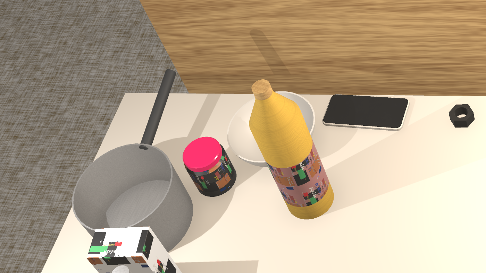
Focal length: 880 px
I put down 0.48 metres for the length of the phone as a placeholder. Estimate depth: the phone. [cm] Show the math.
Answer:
True span ≈ 15.9 cm
Opposite edges: (326, 110), (406, 114)
Apparent span = √((406 - 326)² + (114 - 110)²) = 80 px
Distance from the camera = focal length × true span / apparent span = 880 × 15.9 / 80 = 174.9 cm
